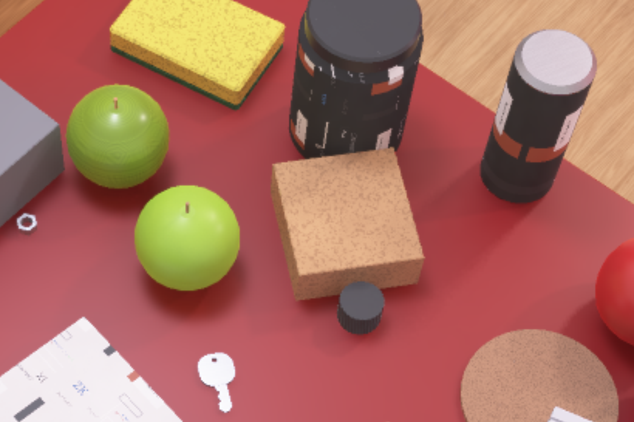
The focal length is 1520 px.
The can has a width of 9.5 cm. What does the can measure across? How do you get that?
Actual size ≈ 9.5 cm (your figure)
Answer: 9.5 cm
